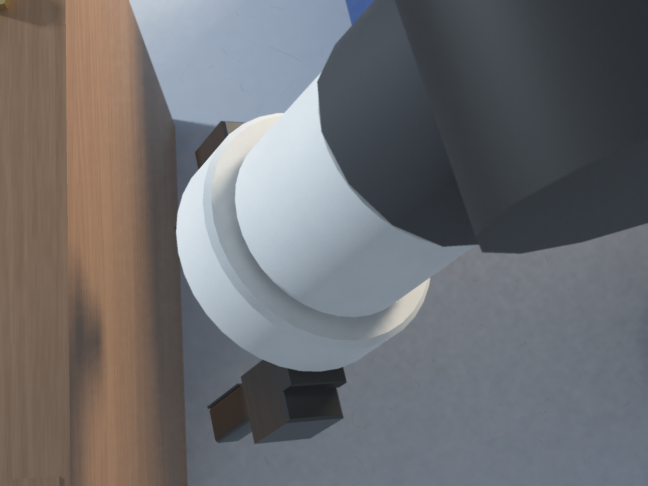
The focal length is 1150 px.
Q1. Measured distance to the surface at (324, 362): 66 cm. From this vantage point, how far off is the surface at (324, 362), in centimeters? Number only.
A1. 66

